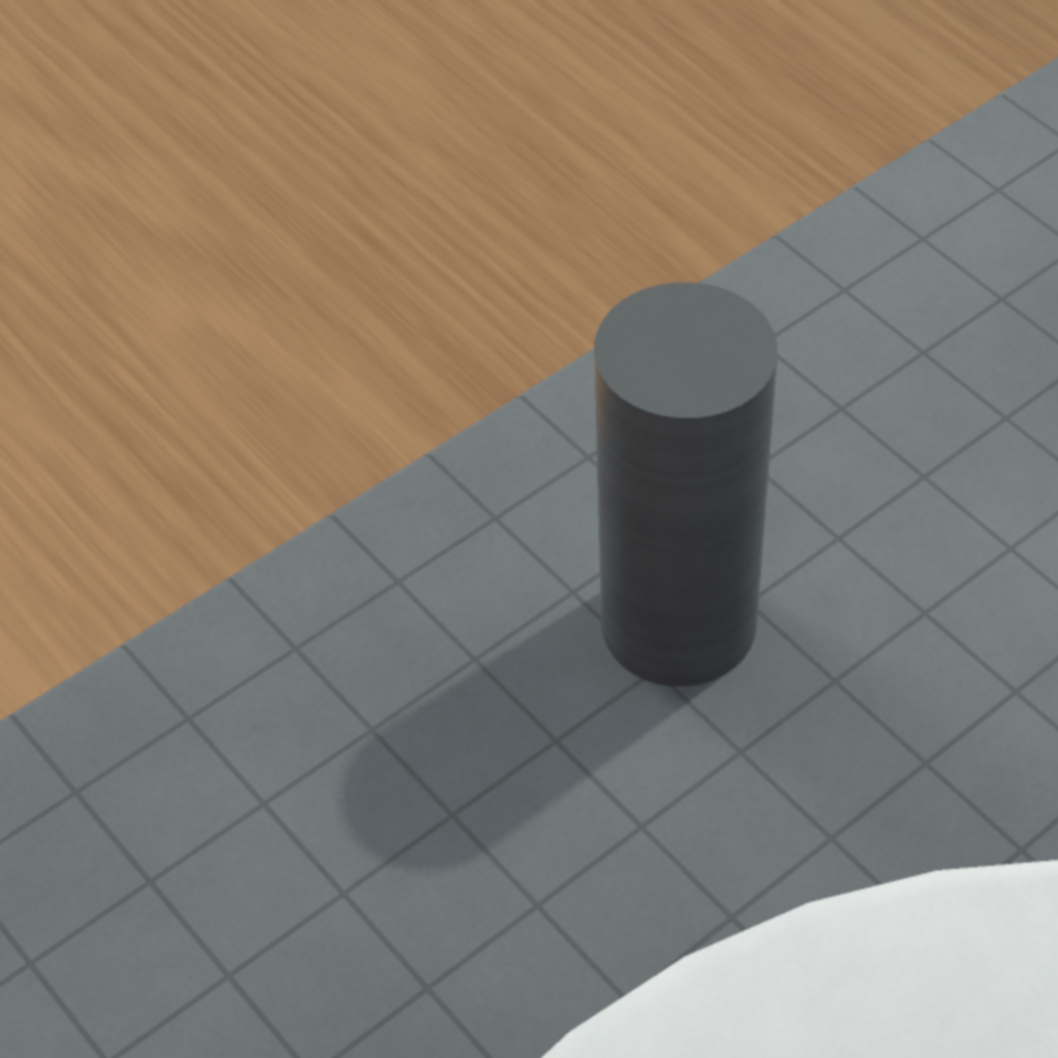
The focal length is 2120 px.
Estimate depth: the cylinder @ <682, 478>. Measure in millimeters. approximately 284 millimetres
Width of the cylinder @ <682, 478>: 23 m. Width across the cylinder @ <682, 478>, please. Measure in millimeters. I think there's been a mix-up: it looks like 23 millimetres, not 23 m.
